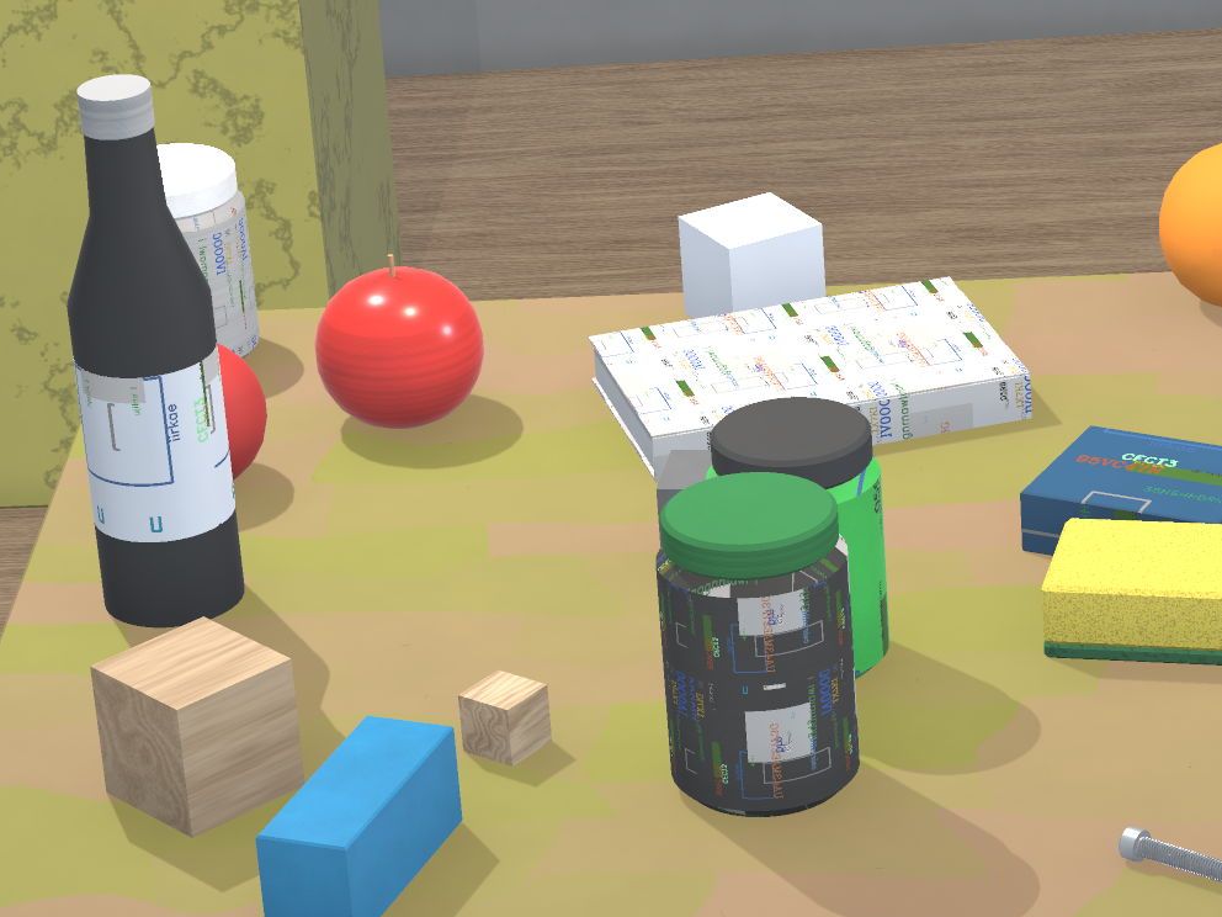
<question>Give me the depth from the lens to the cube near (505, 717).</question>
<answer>2 metres</answer>
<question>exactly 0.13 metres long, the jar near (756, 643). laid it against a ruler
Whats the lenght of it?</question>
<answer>0.13 metres</answer>
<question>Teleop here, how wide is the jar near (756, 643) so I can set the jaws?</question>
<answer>0.07 metres</answer>
